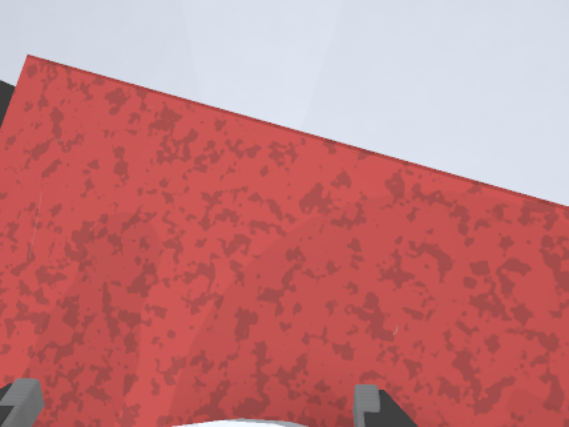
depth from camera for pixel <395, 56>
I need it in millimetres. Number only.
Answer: 1125
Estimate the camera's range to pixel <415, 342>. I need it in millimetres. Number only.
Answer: 235
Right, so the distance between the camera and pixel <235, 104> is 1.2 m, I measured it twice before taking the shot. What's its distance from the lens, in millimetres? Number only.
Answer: 1200
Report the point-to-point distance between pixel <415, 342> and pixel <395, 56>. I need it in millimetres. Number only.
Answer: 961
